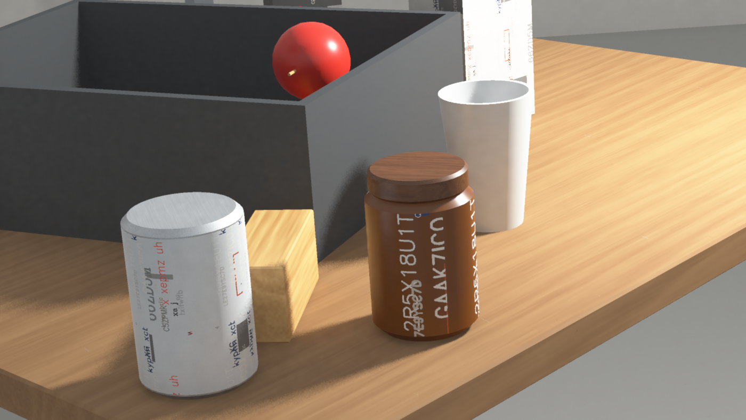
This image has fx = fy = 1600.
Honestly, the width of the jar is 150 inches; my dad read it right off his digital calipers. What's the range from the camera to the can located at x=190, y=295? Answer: 37 inches.
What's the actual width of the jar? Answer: That 150 inches doesn't fit this picture. I'd estimate 2.7 inches.
